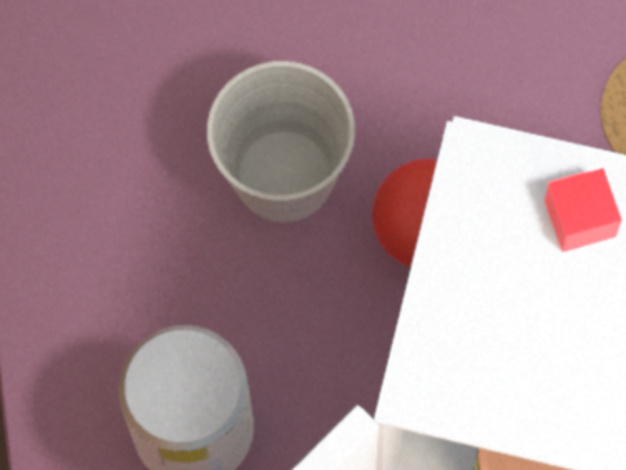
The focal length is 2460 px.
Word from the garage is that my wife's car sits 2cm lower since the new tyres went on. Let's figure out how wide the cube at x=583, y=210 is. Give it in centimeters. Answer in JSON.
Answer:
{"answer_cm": 3}
